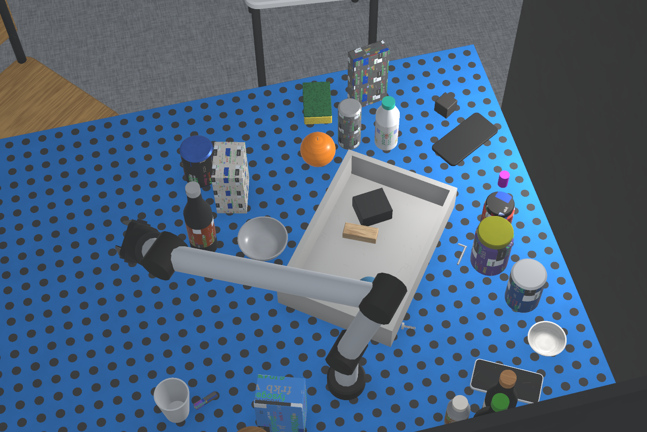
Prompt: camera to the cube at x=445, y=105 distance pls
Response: approximately 2.57 m

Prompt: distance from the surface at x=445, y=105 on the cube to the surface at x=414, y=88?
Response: approximately 0.11 m

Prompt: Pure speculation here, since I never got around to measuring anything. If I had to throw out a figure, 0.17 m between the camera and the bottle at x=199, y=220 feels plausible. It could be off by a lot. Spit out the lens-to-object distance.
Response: approximately 2.28 m

